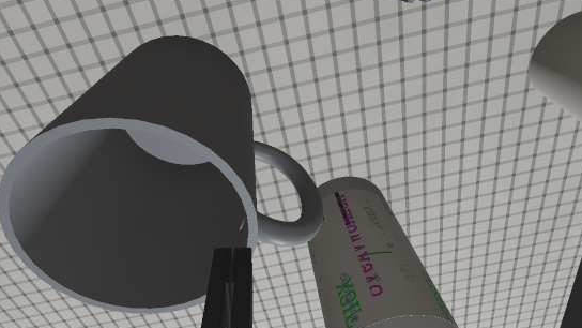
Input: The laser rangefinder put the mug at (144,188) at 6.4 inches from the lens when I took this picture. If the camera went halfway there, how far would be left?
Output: That comes to 3.2 inches.
